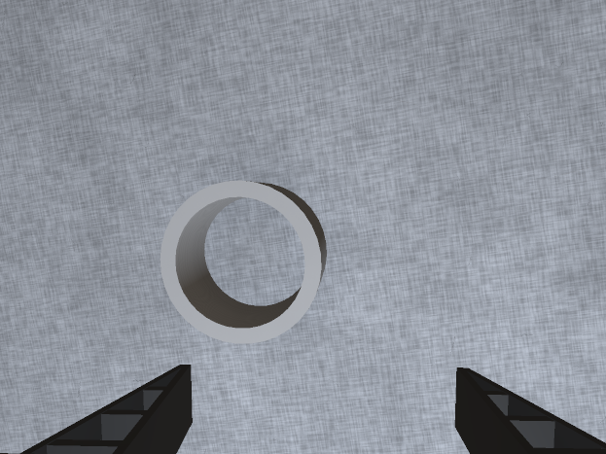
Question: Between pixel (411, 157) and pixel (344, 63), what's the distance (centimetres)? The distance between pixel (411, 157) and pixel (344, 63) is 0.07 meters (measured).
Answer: It comes to 7 centimeters.

